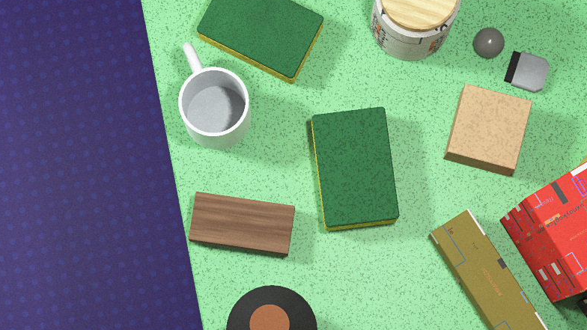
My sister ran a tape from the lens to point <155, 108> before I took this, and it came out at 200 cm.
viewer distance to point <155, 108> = 200 cm
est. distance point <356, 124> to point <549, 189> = 19 cm
